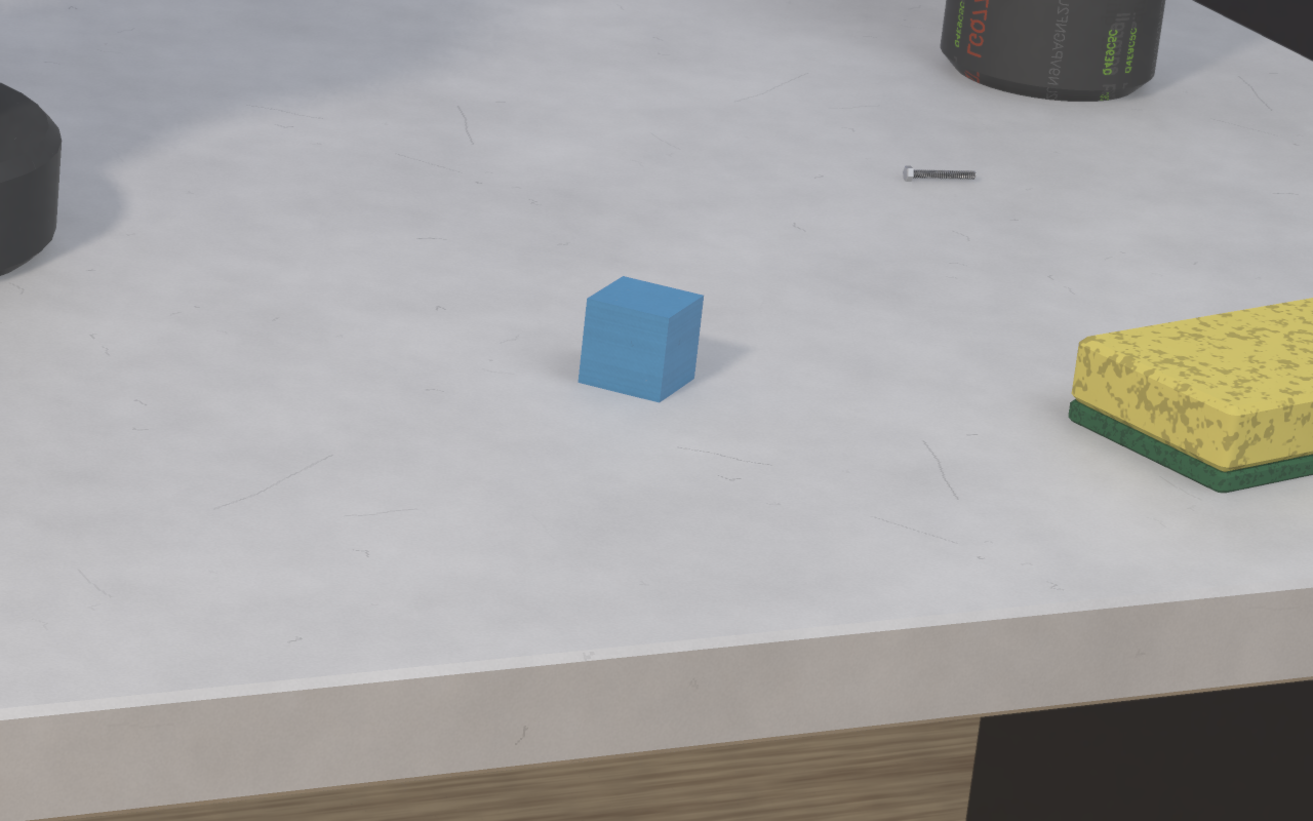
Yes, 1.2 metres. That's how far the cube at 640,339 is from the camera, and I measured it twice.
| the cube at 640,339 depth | 1.2 metres |
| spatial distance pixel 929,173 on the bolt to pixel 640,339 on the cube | 0.25 metres |
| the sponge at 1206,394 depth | 1.18 metres |
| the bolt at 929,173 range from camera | 1.42 metres |
